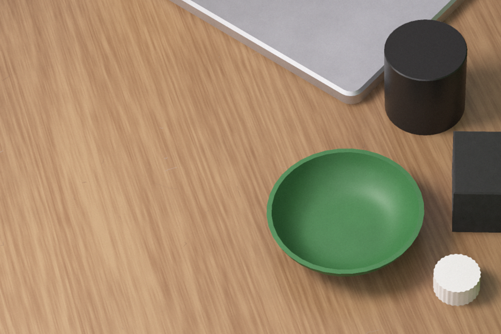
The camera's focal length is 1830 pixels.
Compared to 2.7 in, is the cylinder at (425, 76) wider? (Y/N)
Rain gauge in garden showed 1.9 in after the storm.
N.
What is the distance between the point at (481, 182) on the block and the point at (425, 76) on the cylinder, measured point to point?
Measured in 3D, the distance from the point at (481, 182) on the block to the point at (425, 76) on the cylinder is 3.1 in.
